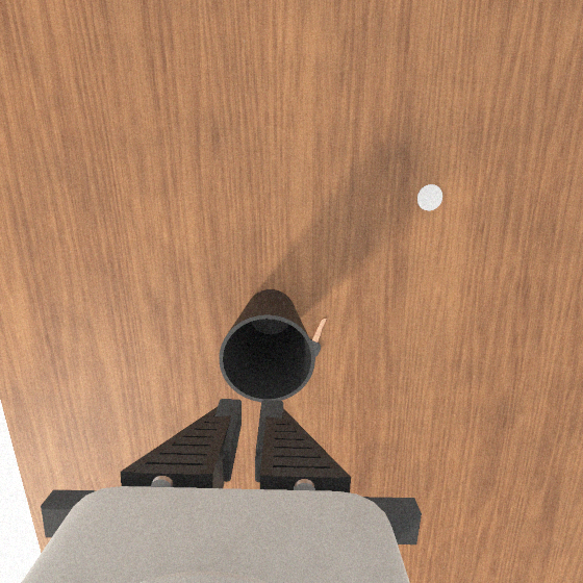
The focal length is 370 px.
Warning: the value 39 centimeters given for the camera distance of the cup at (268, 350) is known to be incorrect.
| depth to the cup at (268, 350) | 36 centimeters |
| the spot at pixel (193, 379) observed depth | 40.6 centimeters |
